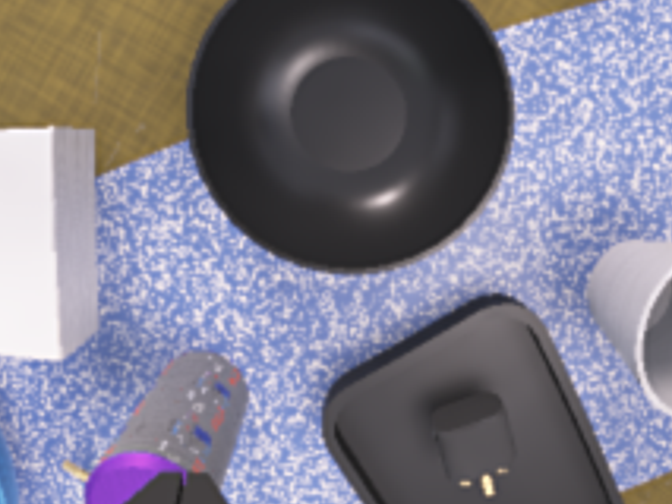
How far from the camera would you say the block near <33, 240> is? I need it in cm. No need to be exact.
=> 29 centimetres
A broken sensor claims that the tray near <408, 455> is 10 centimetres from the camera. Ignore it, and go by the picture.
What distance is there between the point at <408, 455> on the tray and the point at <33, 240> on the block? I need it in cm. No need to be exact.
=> 24 centimetres
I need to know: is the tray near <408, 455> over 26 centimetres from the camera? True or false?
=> true
